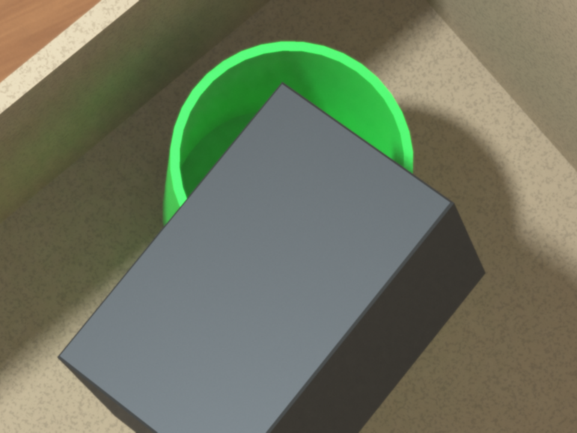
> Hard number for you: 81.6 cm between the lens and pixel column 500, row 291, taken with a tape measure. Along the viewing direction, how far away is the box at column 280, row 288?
The depth is 67 cm.
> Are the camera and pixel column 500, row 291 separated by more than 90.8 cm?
no
